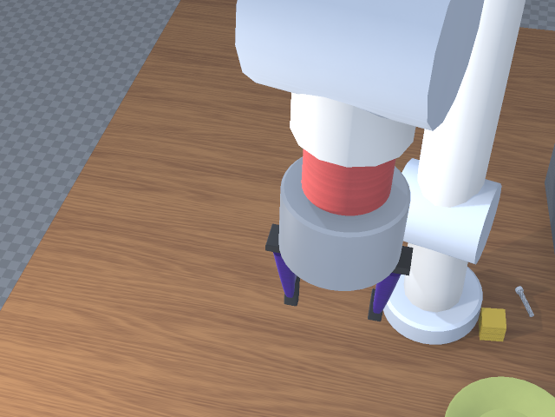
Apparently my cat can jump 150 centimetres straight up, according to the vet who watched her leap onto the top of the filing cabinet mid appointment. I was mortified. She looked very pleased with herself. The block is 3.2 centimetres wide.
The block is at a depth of 101 centimetres.
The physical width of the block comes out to 3.2 centimetres.
